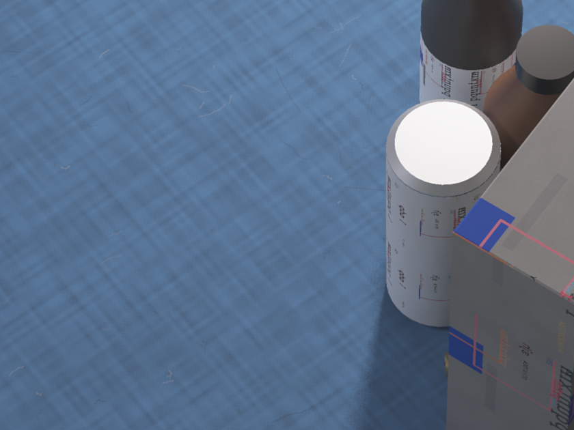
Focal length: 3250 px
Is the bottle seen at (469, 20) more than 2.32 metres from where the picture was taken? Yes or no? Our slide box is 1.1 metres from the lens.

no

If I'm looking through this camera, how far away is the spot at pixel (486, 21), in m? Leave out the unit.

1.55

